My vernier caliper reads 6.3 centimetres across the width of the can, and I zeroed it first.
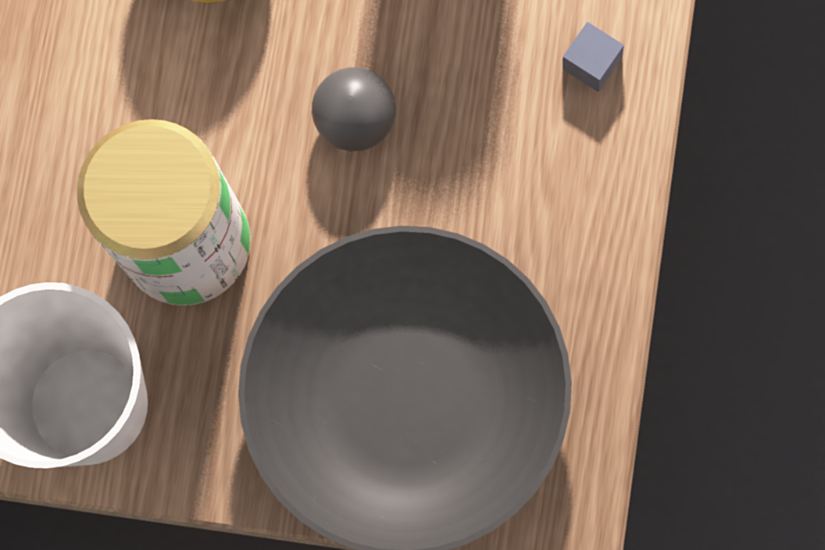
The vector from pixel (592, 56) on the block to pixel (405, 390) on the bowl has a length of 19.3 centimetres.
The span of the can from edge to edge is 6.3 centimetres.
